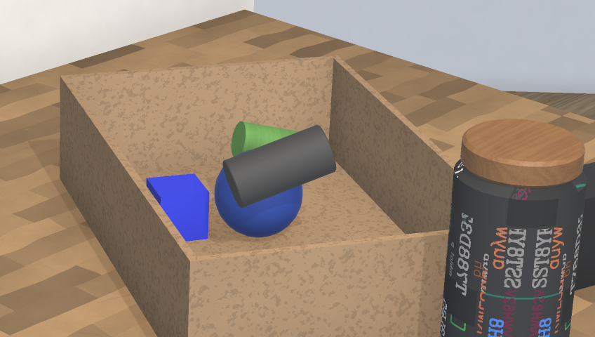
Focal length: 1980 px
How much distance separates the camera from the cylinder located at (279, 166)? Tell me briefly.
About 1.215 m from the camera.

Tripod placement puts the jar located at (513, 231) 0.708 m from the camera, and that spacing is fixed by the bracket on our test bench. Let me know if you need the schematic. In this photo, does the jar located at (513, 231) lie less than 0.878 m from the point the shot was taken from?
yes

